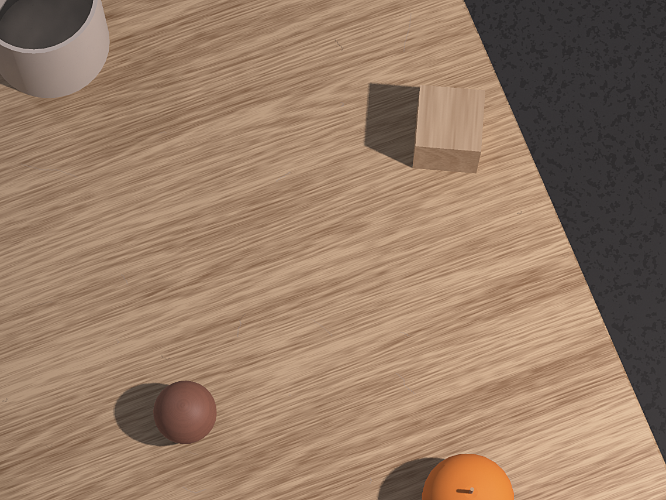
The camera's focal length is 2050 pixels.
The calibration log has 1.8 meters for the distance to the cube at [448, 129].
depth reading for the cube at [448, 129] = 1.8 meters
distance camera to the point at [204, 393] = 1.74 meters
